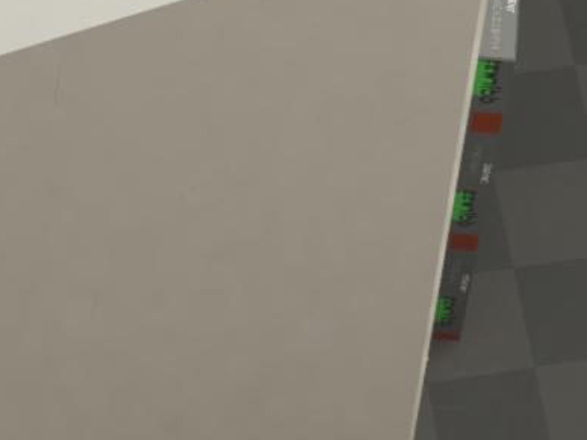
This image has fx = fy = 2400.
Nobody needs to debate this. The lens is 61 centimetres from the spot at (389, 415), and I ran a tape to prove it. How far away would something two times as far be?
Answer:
122 centimetres.
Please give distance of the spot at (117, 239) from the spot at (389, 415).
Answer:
16.9 centimetres.
